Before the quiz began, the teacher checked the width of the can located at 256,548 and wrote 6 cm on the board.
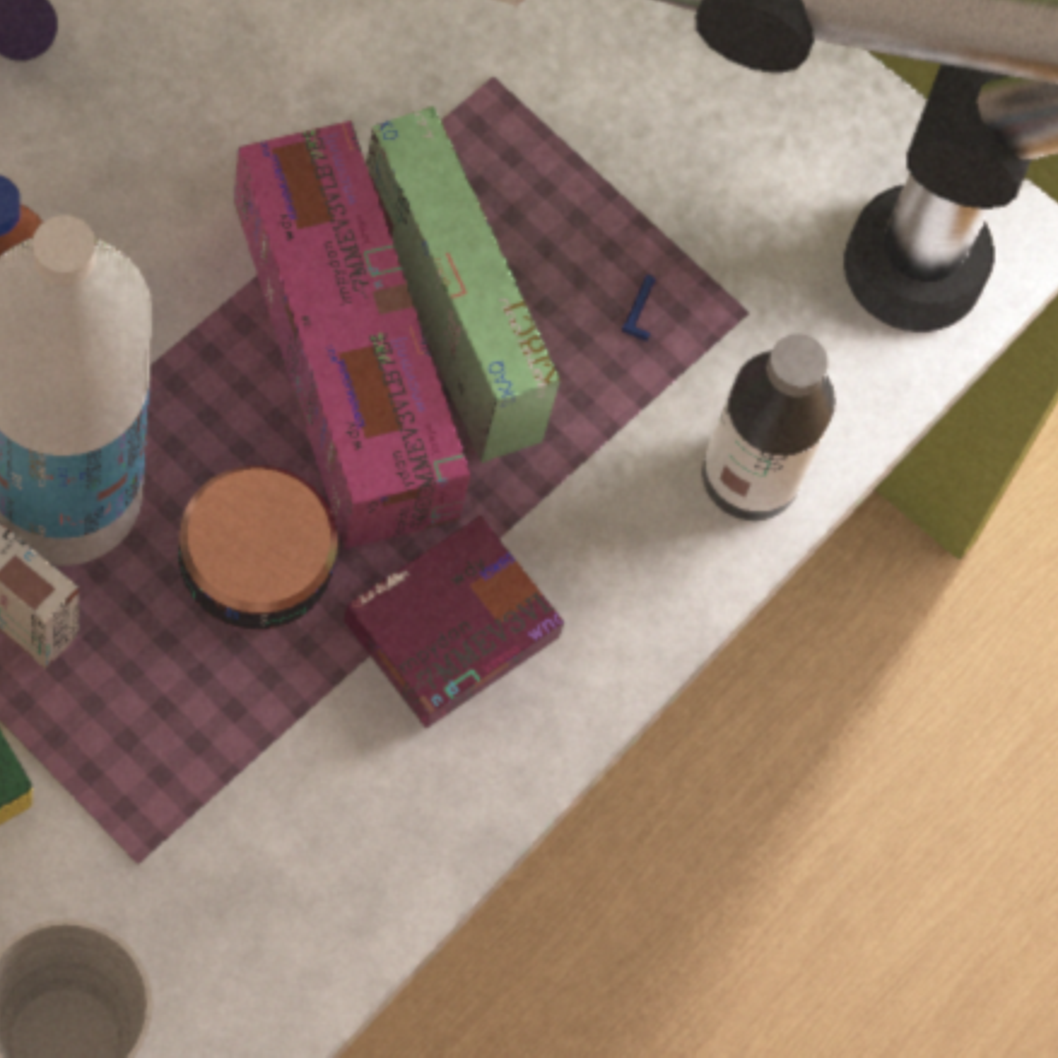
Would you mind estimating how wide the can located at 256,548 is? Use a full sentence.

The can located at 256,548 measures 6 cm across.

